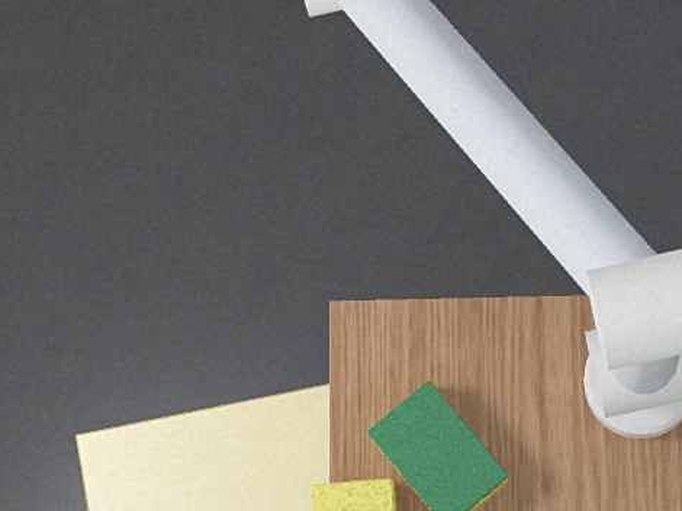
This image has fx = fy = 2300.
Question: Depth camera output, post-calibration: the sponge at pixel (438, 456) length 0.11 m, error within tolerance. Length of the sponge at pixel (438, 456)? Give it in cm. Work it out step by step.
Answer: Actual size ≈ 11.0 cm (as stated)
Answer: 11.0 cm
